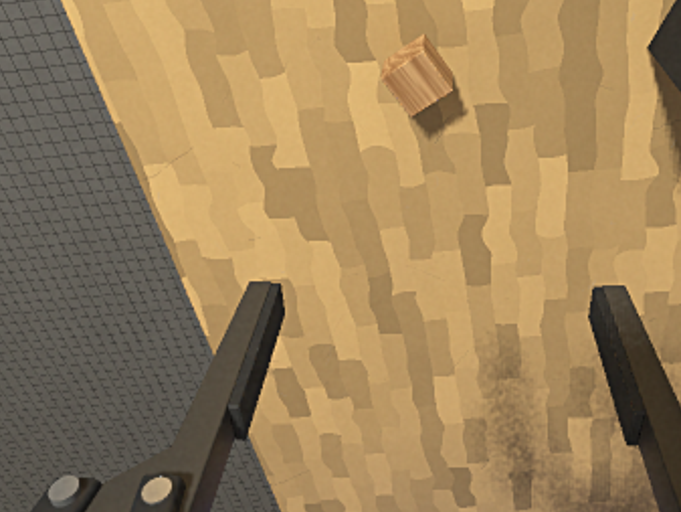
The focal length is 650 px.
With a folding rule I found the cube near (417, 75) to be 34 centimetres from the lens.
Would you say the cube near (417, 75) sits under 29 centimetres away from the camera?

No

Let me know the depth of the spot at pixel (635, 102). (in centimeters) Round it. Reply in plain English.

Depth: 36 centimetres.

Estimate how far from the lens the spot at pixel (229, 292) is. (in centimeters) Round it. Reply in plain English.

50 centimetres from the camera.

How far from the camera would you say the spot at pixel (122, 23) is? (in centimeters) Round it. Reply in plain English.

The camera is 38 centimetres from the spot at pixel (122, 23).

